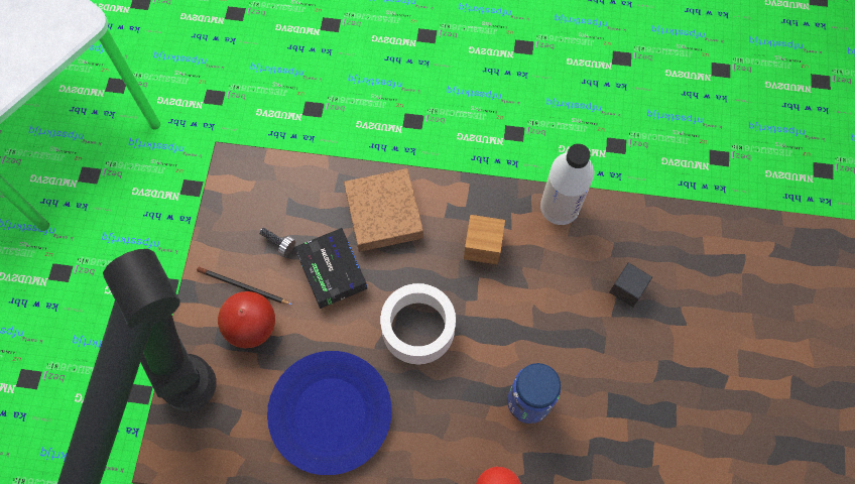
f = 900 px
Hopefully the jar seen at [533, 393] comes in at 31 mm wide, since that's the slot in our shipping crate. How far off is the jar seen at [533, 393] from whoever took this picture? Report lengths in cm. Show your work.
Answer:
True size ≈ 5.7 cm
Edge pixels: (514, 383), (555, 404)
Apparent size = √((555 − 514)² + (404 − 383)²) = 46 px
Depth = focal length × true size / apparent size = 900 × 5.7 / 46 = 111.5 cm
